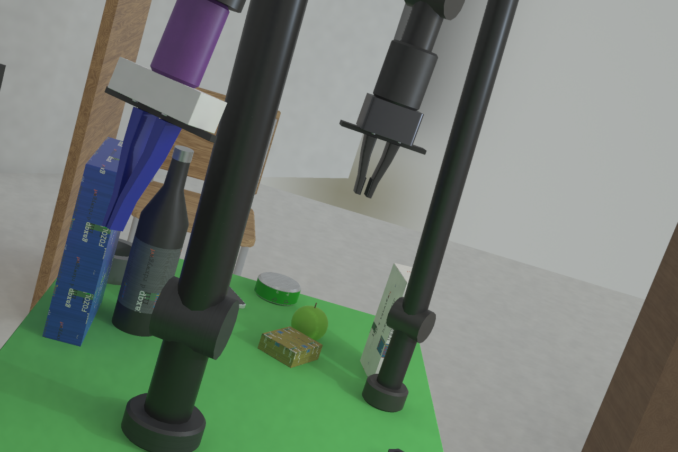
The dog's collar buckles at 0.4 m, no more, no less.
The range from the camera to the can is 1.9 m.
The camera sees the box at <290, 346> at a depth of 1.7 m.
